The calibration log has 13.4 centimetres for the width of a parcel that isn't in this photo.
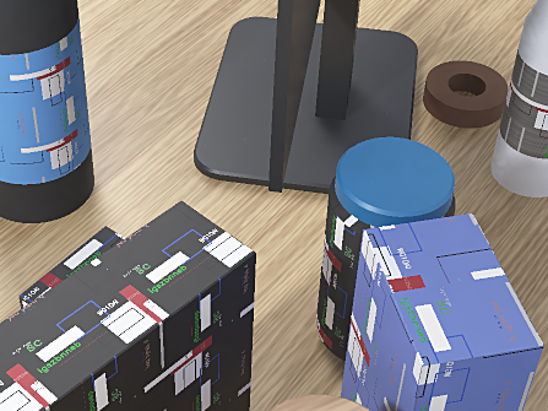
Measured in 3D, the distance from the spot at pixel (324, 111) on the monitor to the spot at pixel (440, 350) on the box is 38.8 centimetres.
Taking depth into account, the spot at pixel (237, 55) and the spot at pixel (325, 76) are 11.7 centimetres apart.
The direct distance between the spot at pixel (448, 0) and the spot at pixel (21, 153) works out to 47.8 centimetres.
